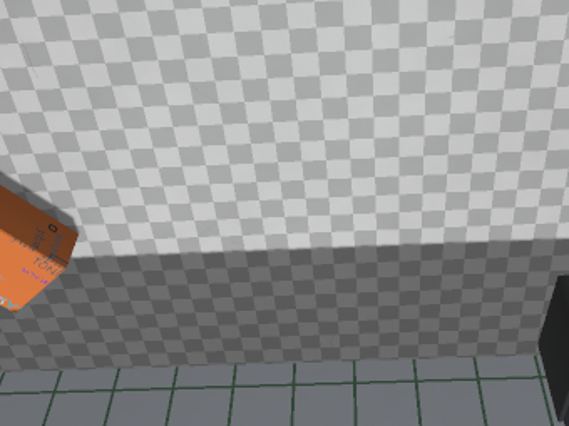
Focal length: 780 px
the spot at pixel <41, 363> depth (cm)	54.5
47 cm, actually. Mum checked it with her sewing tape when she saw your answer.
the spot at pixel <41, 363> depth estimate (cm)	47
